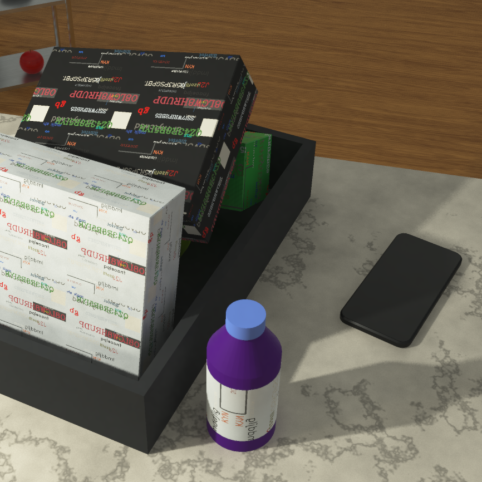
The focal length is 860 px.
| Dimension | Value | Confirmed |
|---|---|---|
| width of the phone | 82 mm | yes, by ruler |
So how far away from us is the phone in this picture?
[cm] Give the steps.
Real span ≈ 8.2 cm, as given
Edge pixels: (371, 269), (433, 308)
Apparent span = √((433 − 371)² + (308 − 269)²) = 73 px
Distance = focal length × real span / apparent span = 860 × 8.2 / 73 = 96.6 cm
